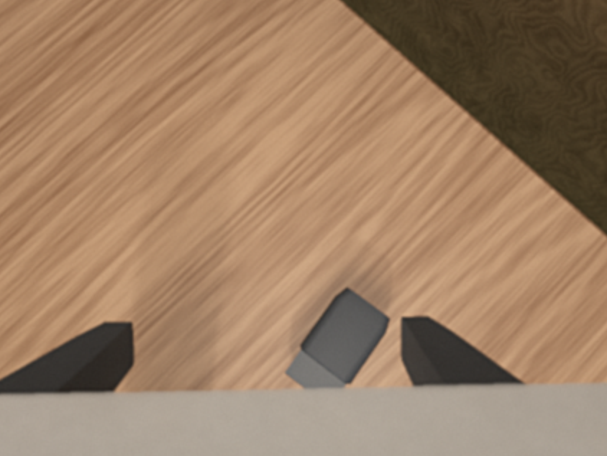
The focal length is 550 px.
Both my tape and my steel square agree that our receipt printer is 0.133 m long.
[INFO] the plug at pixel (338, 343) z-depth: 0.229 m
